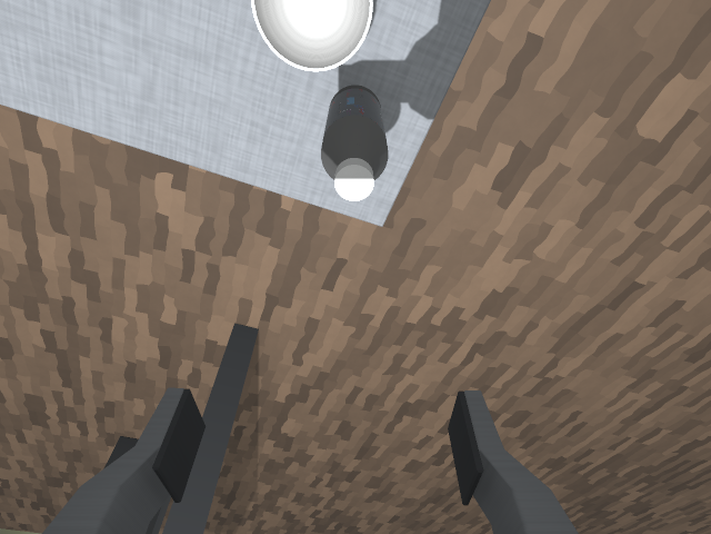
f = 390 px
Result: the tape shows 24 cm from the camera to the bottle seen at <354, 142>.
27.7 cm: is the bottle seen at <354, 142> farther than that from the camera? no
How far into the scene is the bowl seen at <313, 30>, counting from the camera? 29.9 cm
